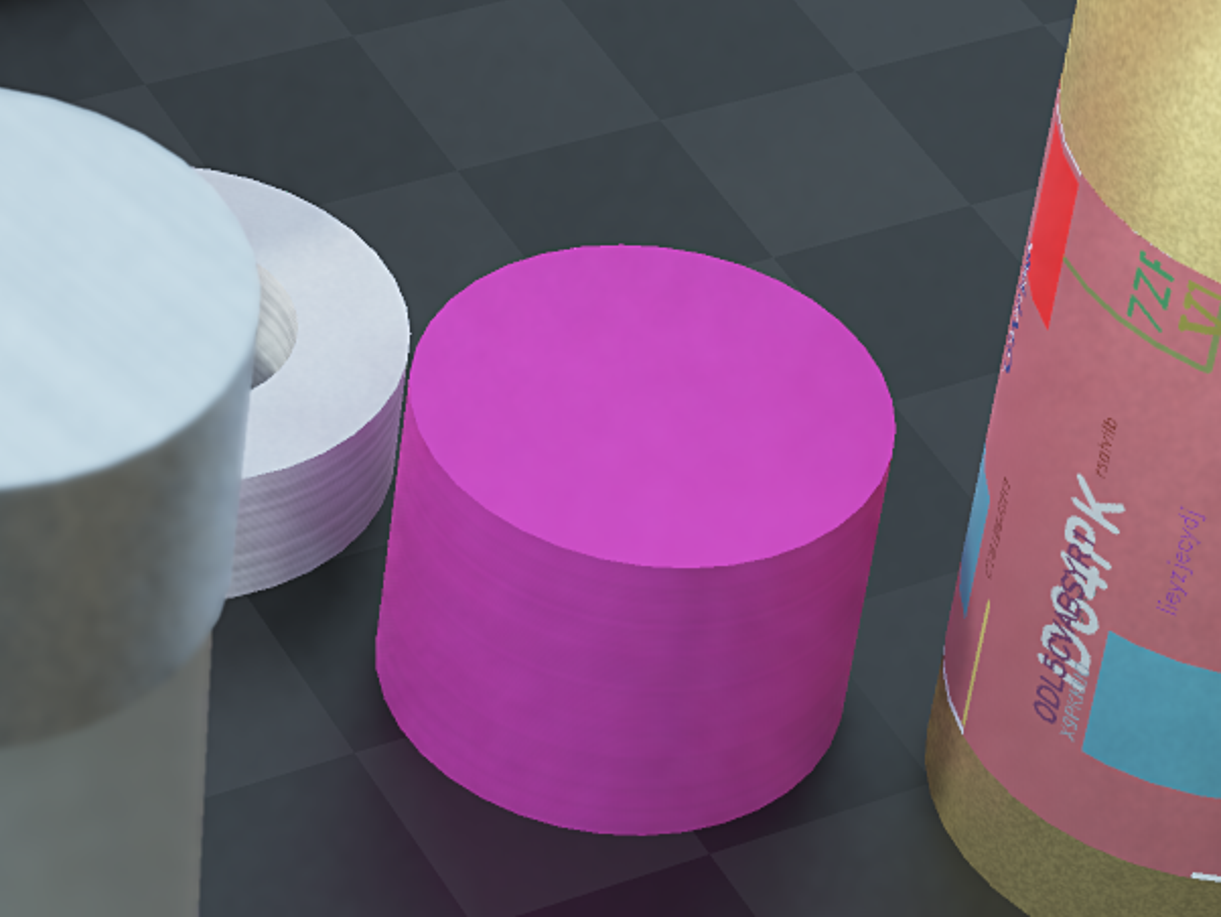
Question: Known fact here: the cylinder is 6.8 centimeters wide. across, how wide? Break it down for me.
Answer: True span ≈ 6.8 cm (given)
No estimate is needed, so the answer is 6.8 cm.
